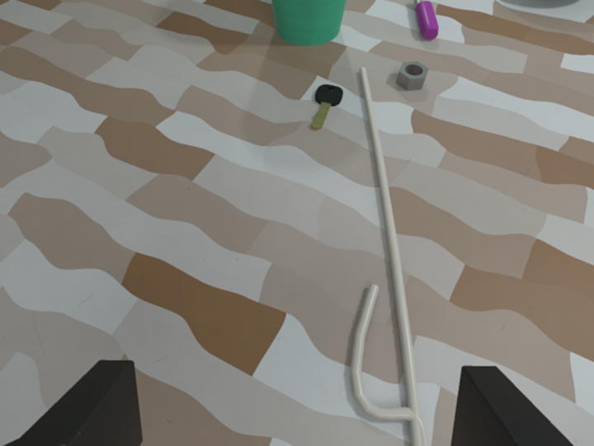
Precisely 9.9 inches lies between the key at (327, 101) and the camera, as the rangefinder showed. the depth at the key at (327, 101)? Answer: The distance between the lens and the key at (327, 101) is 9.9 inches.
